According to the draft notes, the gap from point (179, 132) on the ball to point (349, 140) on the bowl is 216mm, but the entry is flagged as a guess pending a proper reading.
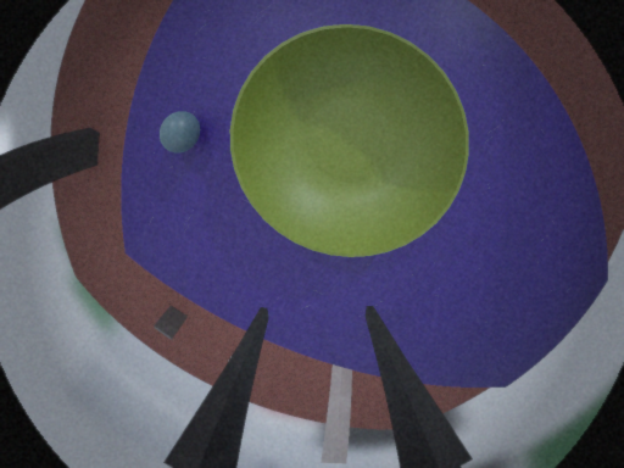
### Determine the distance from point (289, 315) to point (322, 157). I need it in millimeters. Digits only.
214

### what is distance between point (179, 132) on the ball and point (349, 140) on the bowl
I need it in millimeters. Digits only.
156

